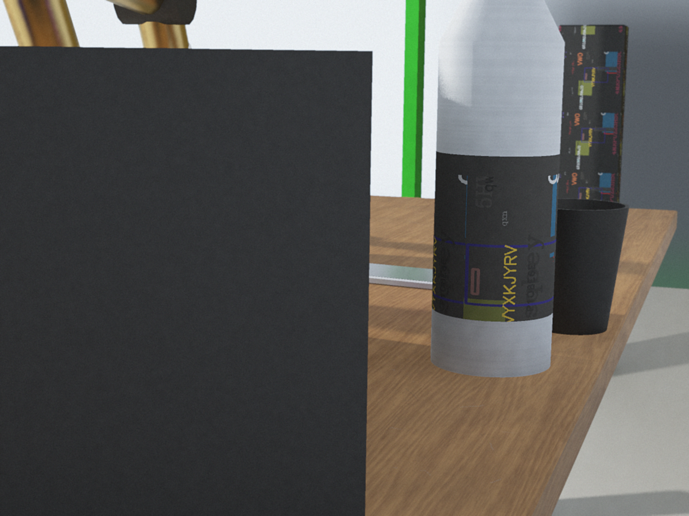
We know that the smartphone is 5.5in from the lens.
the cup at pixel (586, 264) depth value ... 35.5in
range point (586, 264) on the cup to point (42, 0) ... 21.3in
